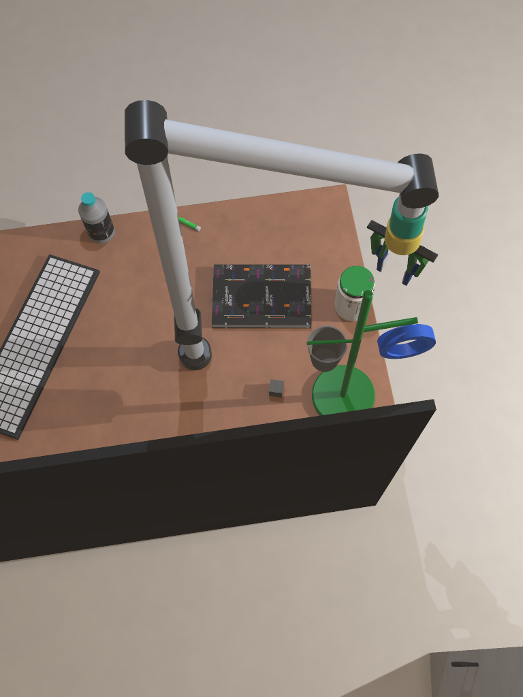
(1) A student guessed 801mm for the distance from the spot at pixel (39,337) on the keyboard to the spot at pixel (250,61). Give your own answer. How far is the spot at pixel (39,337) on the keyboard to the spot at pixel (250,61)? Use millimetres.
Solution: 1578mm.
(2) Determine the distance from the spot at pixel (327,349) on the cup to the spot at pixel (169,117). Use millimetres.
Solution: 1555mm.
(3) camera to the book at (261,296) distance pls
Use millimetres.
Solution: 1779mm.
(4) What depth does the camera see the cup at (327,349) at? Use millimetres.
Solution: 1531mm.
